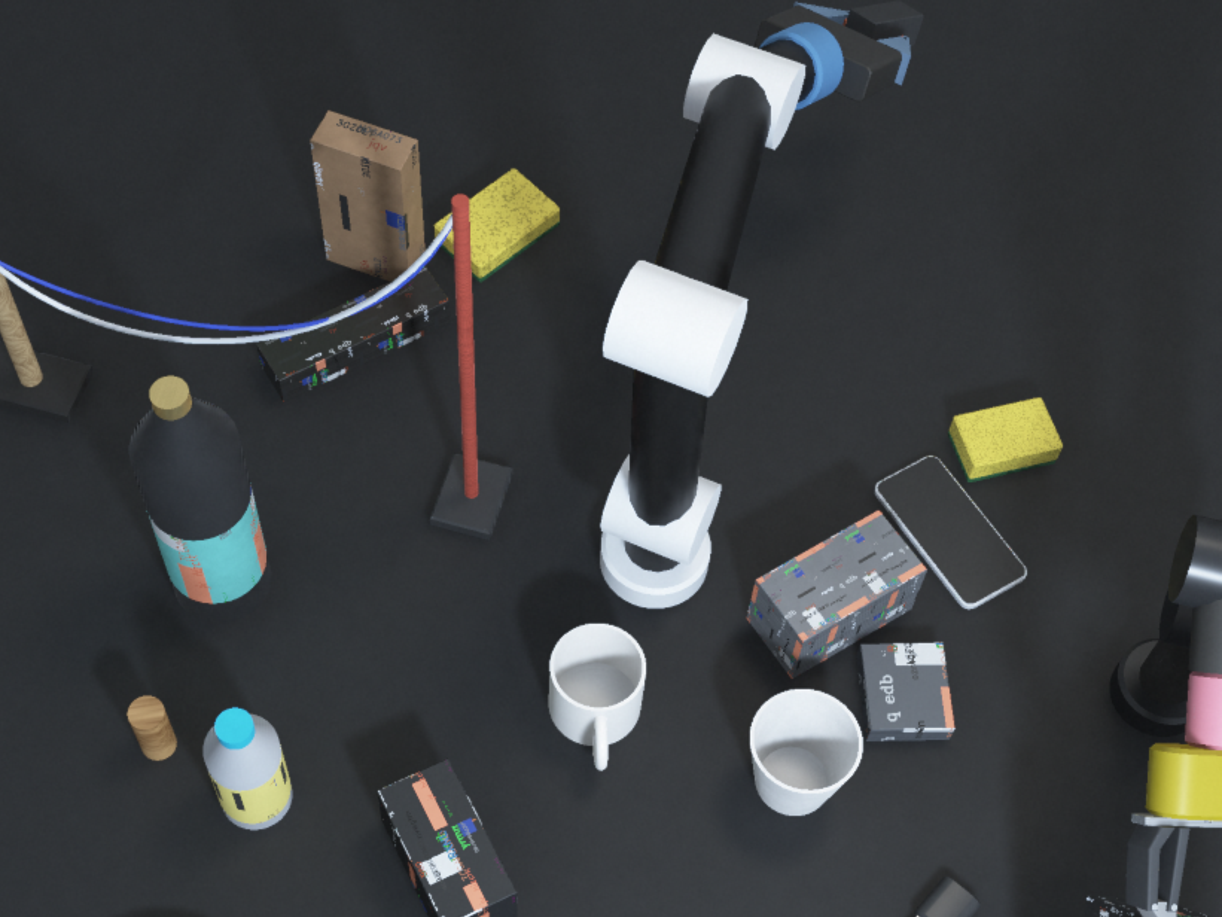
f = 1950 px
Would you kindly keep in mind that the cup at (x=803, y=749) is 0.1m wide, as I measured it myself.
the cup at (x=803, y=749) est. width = 0.1m
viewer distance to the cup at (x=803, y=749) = 1.67m
